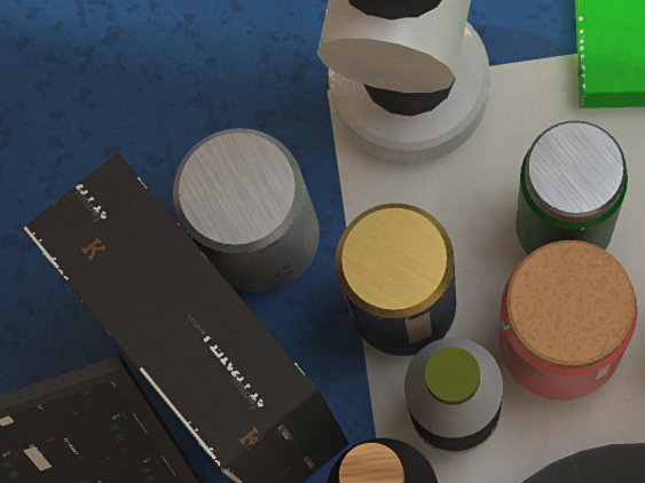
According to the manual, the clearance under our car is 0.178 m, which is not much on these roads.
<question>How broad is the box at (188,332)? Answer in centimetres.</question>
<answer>6.1</answer>
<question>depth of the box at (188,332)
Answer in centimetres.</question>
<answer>80.9</answer>
